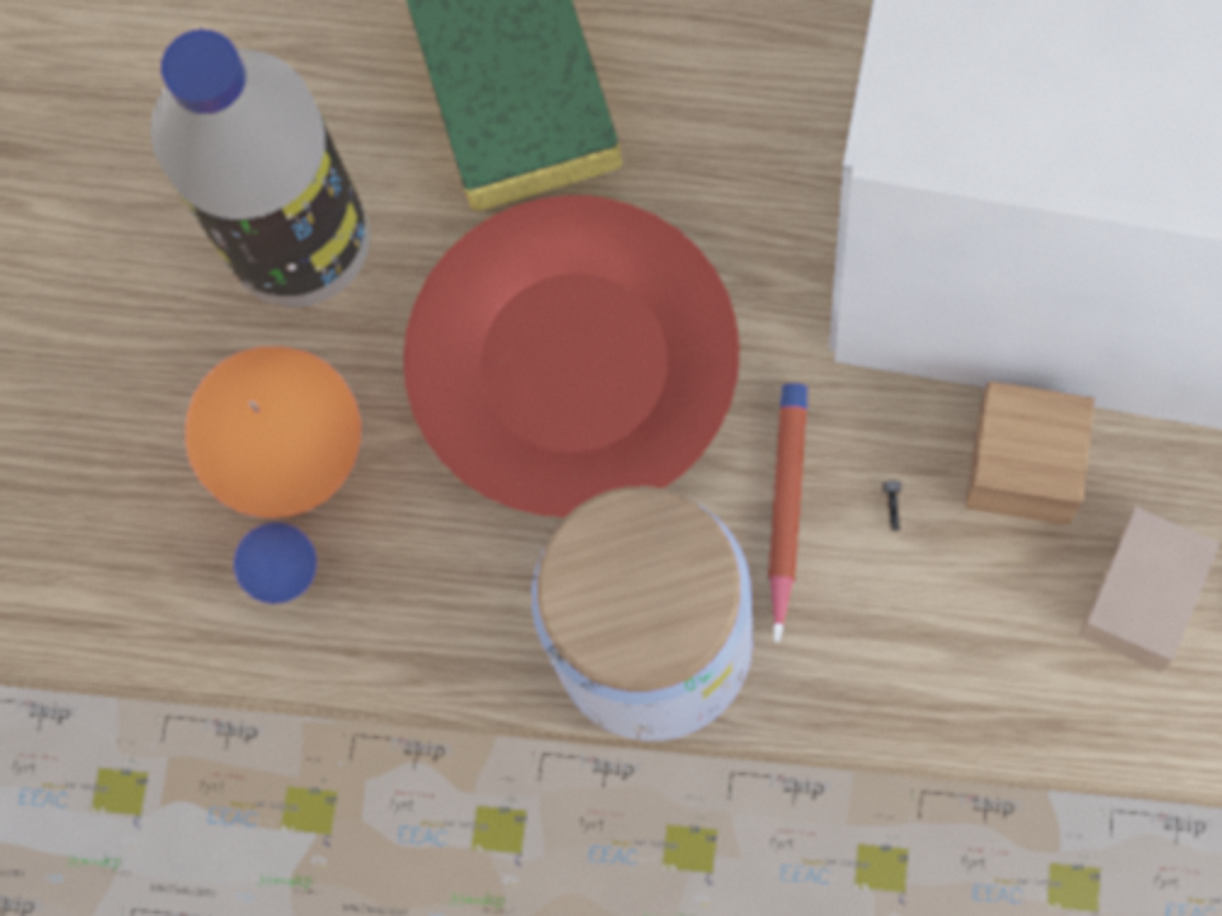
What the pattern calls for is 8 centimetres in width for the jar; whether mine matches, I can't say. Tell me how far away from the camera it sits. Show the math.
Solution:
Real span ≈ 8.3 cm
Endpoints: (535, 618), (749, 608)
Span in the image = sqrt((749 - 535)^2 + (618 - 608)^2) = 214 px
Focal length ≈ 2370 px
Depth = focal length * real span / span in the image = 2370 * 8.3 / 214 = 91.9 cm
